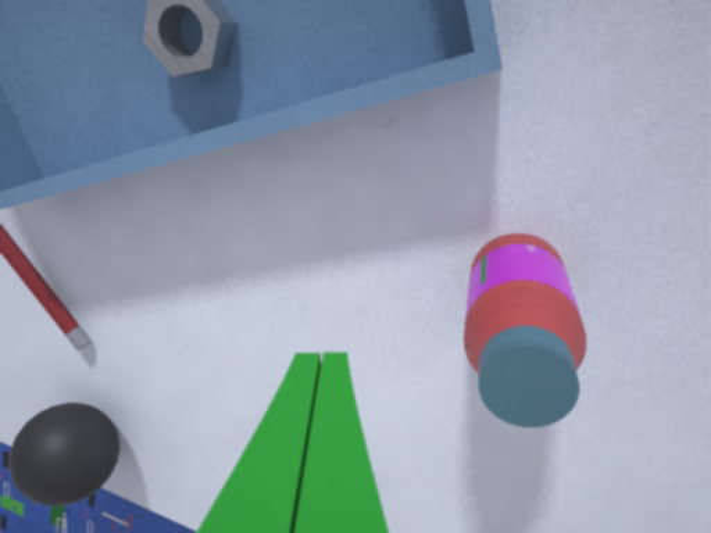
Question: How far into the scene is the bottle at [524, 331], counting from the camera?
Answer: Approximately 16.9 cm.

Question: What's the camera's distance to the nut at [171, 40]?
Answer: Approximately 23 cm.

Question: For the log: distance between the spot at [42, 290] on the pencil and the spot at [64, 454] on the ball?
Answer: Approximately 9.3 cm.

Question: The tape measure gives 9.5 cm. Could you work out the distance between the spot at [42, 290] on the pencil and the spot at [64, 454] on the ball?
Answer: 9.5 cm.

